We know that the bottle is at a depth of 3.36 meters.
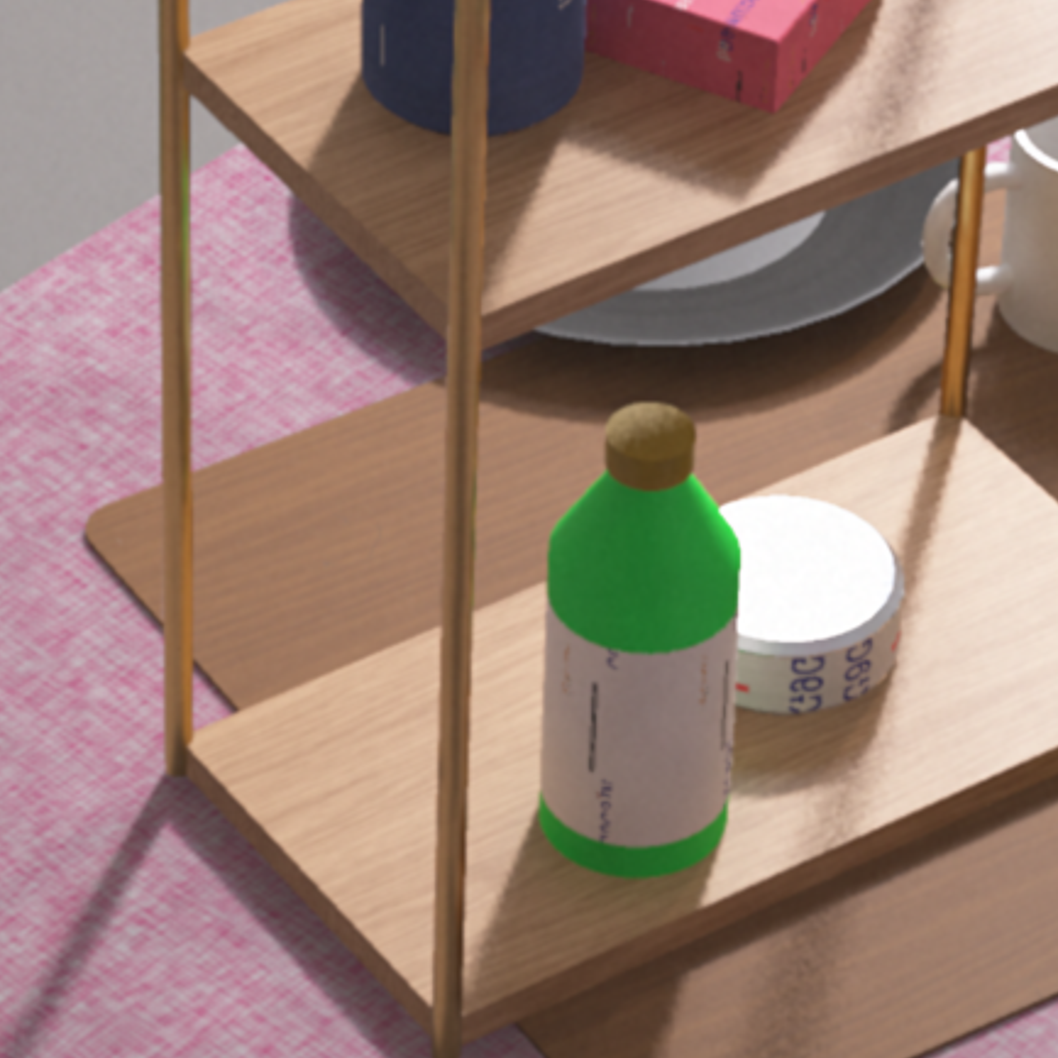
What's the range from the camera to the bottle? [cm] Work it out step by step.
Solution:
Distance = 336.0 cm (given)
There's nothing to calculate: the depth is 336.0 cm.
